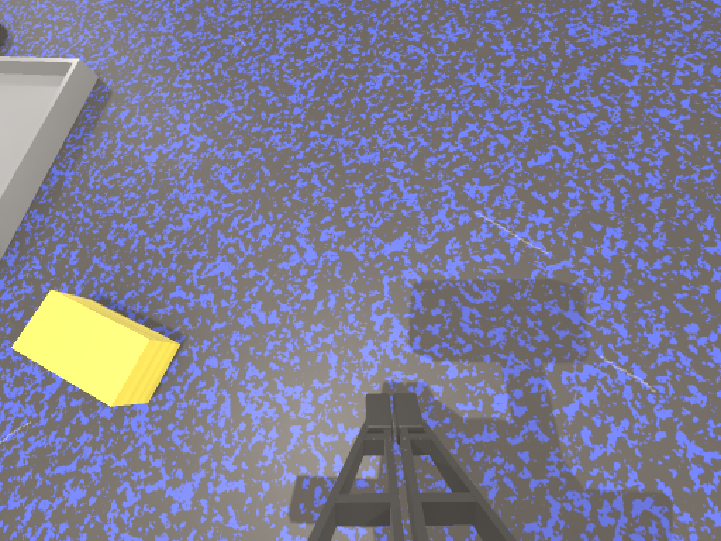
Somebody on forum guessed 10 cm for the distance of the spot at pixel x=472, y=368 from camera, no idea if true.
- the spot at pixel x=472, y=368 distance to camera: 13.2 cm
